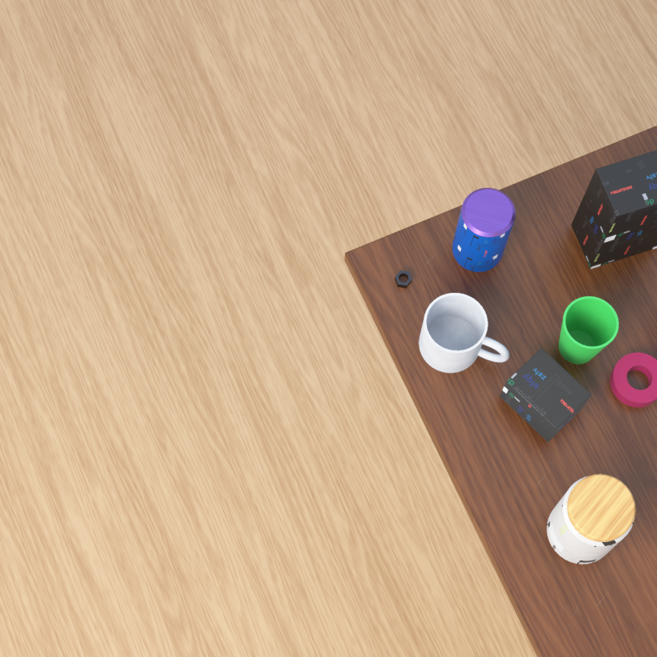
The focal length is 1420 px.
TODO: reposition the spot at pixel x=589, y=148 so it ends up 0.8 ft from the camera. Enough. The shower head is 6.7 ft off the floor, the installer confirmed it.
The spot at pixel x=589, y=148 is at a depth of 9.5 ft.
